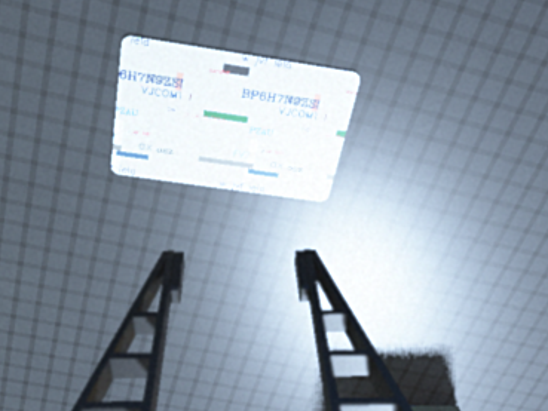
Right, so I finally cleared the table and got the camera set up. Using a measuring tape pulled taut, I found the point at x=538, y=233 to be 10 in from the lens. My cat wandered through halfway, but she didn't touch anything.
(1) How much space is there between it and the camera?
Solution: 10 in
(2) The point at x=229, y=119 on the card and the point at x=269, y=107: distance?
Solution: 0.6 in
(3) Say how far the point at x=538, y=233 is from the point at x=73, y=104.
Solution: 7.5 in
